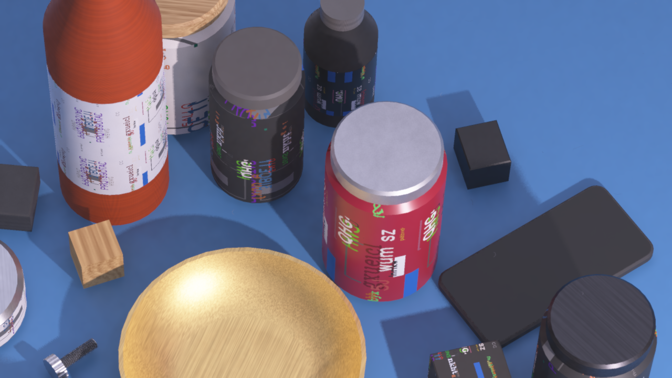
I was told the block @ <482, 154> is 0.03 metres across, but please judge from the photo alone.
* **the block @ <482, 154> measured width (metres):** 0.04
